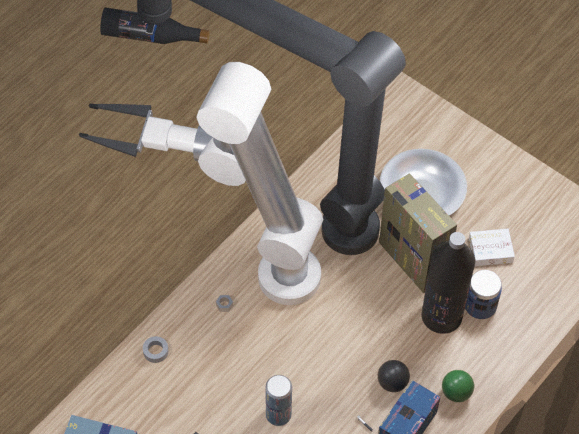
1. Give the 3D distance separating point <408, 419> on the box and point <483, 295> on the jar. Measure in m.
around 0.32 m
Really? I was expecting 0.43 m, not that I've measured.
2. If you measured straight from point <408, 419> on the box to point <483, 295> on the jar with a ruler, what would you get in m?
around 0.32 m
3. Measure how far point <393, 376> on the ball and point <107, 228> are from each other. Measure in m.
around 1.31 m
